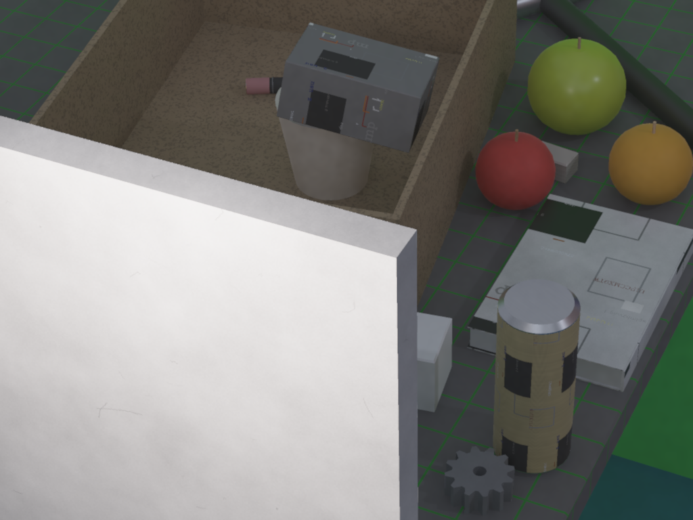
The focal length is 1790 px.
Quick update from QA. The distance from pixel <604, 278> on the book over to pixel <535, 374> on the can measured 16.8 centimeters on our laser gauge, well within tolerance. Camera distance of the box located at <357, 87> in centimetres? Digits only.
107.5
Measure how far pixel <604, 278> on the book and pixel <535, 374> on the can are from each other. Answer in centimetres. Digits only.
16.8
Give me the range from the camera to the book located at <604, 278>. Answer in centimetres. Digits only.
107.2
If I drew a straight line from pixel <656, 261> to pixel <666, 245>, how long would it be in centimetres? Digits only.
1.8
